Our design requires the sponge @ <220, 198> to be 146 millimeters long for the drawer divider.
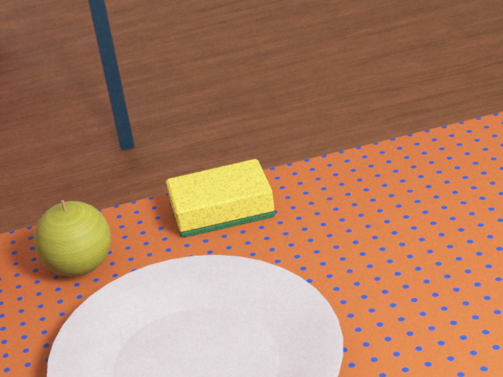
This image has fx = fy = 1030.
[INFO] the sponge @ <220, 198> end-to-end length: 89 millimeters
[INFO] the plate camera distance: 803 millimeters
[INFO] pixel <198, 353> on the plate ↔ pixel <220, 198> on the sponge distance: 170 millimeters
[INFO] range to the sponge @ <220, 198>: 921 millimeters
